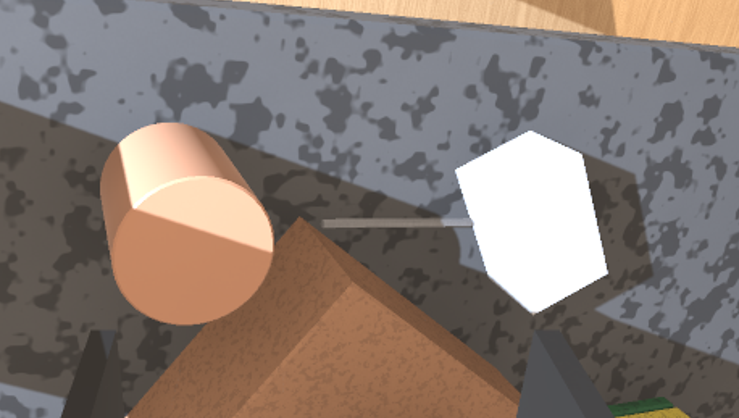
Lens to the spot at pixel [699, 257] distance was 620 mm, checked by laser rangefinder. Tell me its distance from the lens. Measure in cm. The camera is 62 centimetres from the spot at pixel [699, 257].
